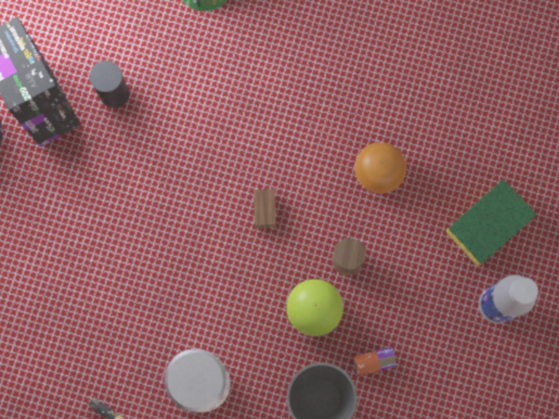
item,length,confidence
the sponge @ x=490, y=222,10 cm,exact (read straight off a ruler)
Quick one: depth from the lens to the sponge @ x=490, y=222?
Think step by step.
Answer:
Actual size = 10.0 cm (your figure)
Edge pixels: (462, 248), (519, 197)
Size in pixels = sqrt((519 - 462)**2 + (248 - 197)**2) = 76 px
Focal length ~ 1050 px
Distance = focal length * actual size / size in pixels = 1050 * 10.0 / 76 = 138.2 cm
